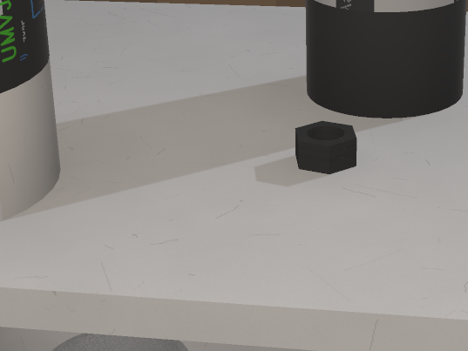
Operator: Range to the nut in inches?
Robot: 15.4 inches
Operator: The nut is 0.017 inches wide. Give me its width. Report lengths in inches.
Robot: It looks closer to 0.8 inches, so I'd double-check that 0.017 inches.
